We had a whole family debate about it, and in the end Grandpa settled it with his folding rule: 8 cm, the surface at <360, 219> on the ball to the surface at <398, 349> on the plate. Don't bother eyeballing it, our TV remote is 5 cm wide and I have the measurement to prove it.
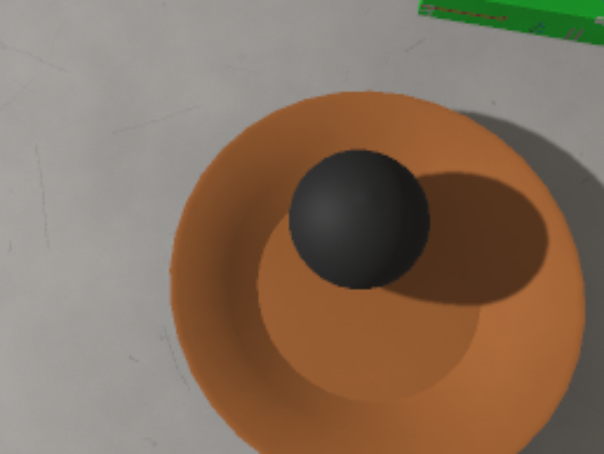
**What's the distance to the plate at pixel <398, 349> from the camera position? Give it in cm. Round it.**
43 cm

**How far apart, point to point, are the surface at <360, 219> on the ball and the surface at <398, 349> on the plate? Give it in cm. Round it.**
8 cm

